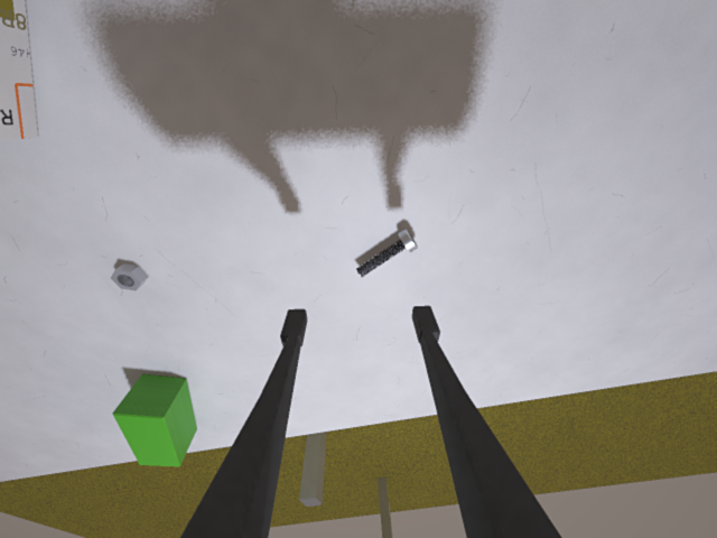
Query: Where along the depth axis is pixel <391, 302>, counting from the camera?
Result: About 20.3 cm.
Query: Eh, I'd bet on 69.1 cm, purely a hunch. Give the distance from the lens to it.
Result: That's 20.3 cm.
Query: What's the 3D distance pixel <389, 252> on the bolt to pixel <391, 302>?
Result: It comes to 5.3 cm.
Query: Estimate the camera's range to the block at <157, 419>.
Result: Approximately 21.4 cm.
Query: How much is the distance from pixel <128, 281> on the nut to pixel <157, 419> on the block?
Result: About 12.4 cm.
